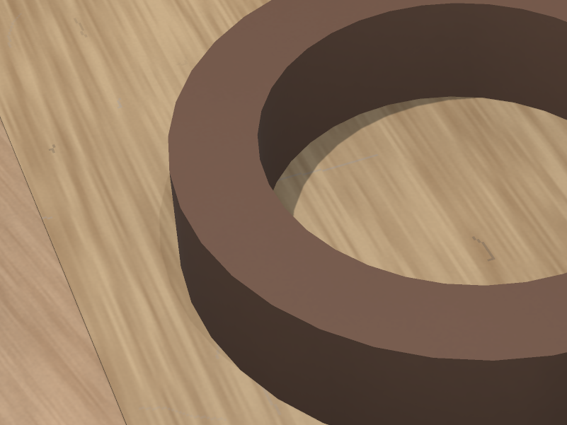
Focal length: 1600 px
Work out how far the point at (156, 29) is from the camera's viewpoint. The depth is 0.349m.
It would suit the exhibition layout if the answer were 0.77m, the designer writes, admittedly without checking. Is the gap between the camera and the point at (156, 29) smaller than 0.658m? Yes.
